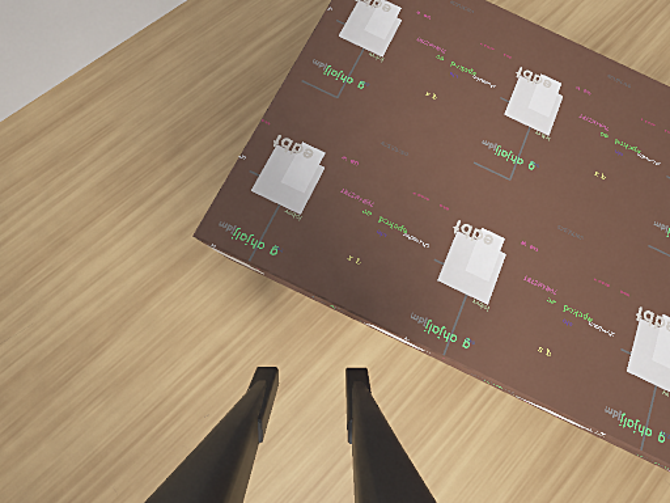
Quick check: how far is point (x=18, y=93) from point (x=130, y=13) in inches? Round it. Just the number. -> 18
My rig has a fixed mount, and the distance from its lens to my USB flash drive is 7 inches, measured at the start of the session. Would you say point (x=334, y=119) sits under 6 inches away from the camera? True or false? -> true
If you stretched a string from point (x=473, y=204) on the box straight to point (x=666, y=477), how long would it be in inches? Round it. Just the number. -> 7
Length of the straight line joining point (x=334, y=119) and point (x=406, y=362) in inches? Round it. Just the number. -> 5
